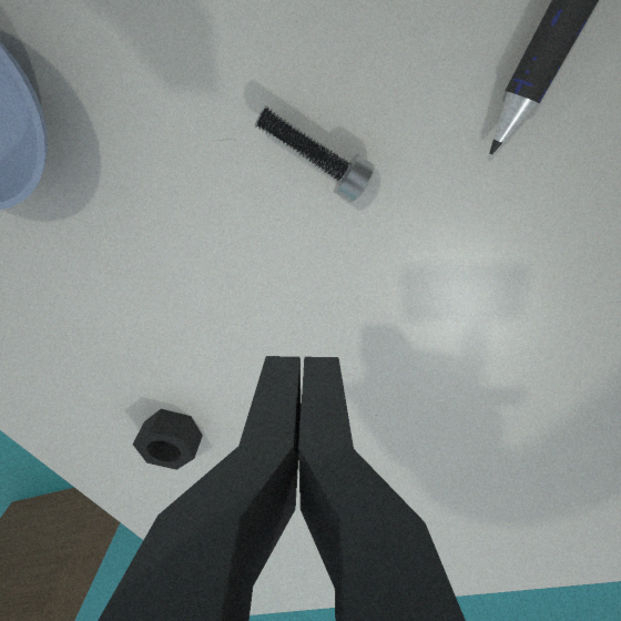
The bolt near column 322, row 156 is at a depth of 16.2cm.
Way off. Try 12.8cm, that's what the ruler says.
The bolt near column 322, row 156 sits 12.8cm from the camera.
